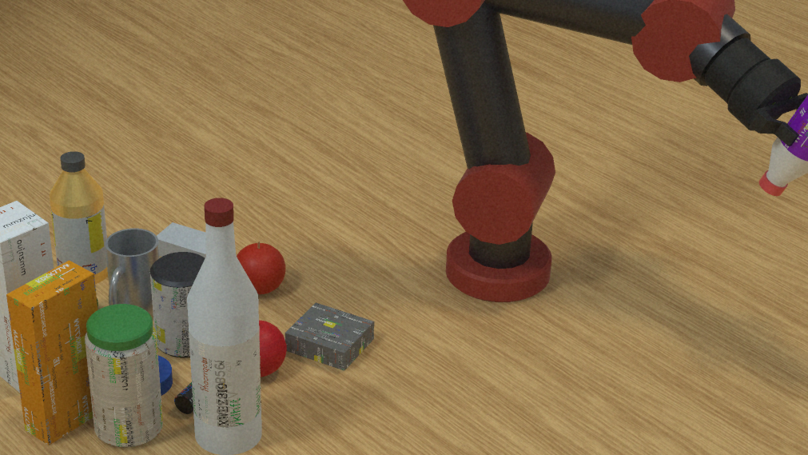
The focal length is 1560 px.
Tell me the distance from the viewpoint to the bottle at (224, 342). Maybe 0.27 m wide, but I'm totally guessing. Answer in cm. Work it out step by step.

True size ~ 7.5 cm
Edges: (188, 328), (258, 324)
Apparent size = sqrt((258 - 188)**2 + (328 - 324)**2) = 70 px
Depth = focal length * true size / apparent size = 1560 * 7.5 / 70 = 167.1 cm
